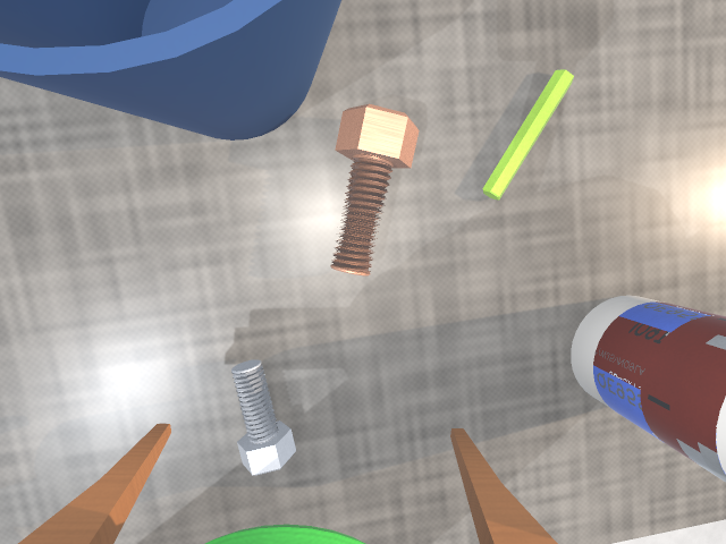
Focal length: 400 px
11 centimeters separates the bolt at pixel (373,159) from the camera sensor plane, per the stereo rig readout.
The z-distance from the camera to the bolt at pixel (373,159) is 11 centimeters.
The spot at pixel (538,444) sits 14 centimeters from the camera.
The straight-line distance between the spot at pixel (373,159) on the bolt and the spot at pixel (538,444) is 12 centimeters.
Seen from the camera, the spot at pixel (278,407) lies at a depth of 13 centimeters.
